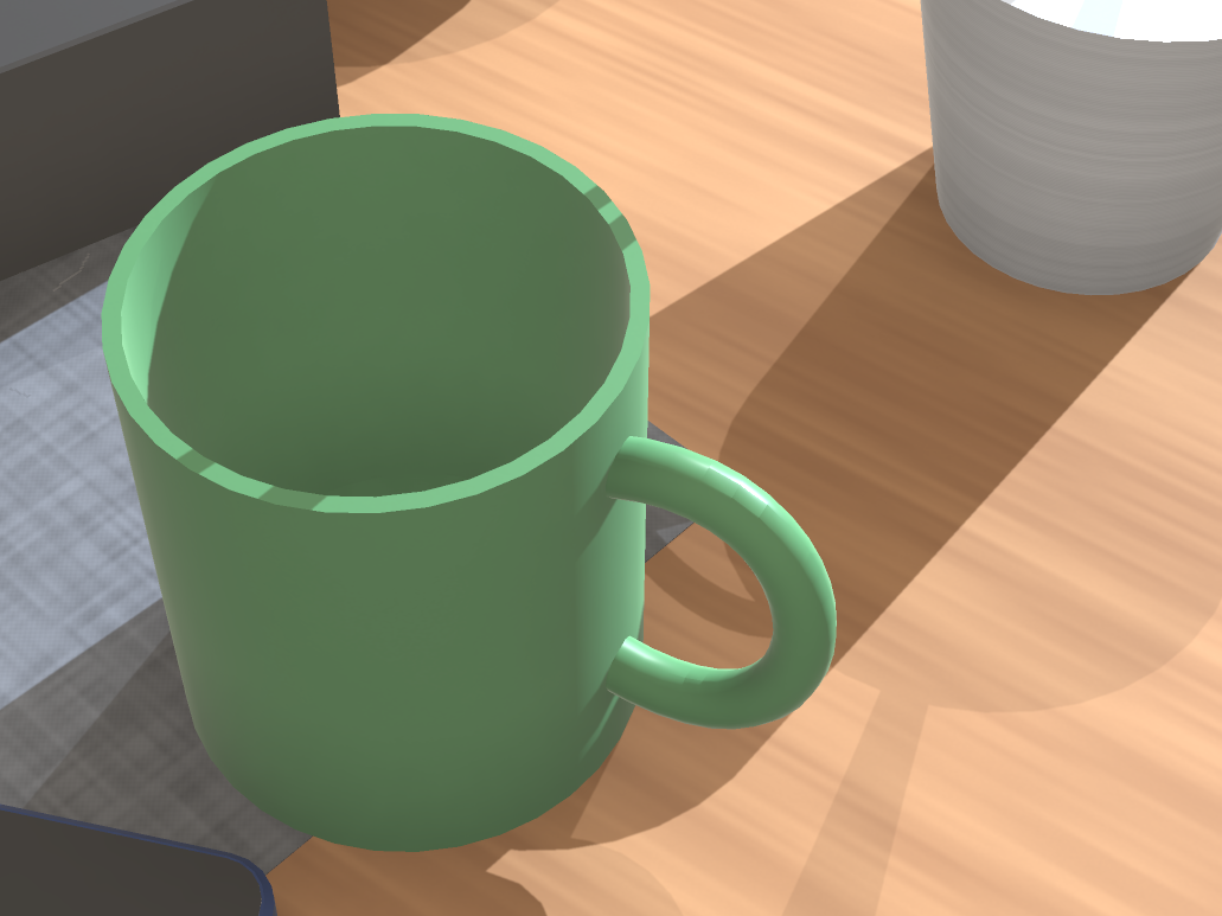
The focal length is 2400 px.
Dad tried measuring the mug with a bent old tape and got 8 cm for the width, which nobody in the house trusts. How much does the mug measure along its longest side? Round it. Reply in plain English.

The true length of the mug, not its pixel size, is 12 cm.

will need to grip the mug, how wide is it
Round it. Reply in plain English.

Edge to edge, the mug spans 9 cm.

